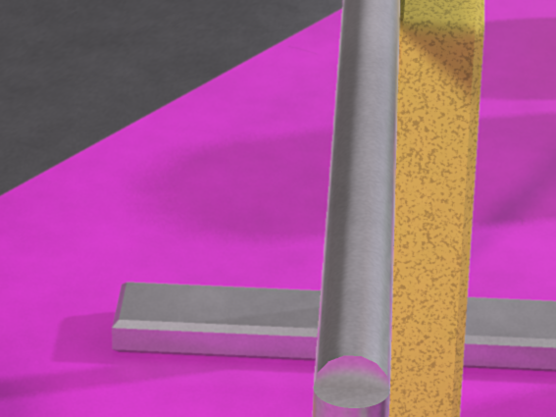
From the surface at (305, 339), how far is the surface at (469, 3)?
Roughly 29.8 centimeters
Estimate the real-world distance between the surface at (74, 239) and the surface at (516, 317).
Roughly 16.6 centimeters
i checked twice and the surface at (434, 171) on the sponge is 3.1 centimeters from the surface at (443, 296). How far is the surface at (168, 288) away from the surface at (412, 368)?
Roughly 28.4 centimeters
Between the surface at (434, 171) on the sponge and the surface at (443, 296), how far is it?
3.1 centimeters
